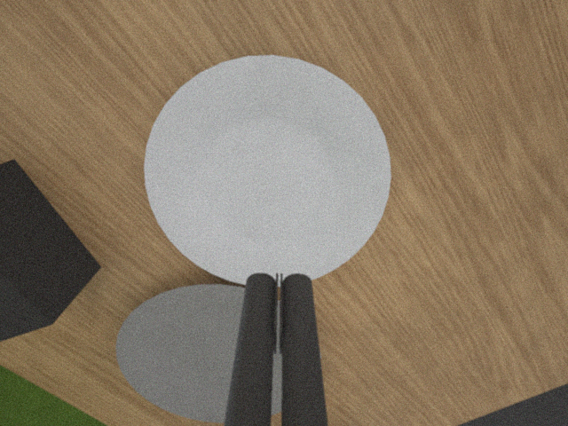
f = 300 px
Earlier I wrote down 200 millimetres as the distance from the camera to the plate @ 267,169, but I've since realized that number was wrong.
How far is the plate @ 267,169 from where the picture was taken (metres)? 0.211 m
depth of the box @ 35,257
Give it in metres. 0.199 m
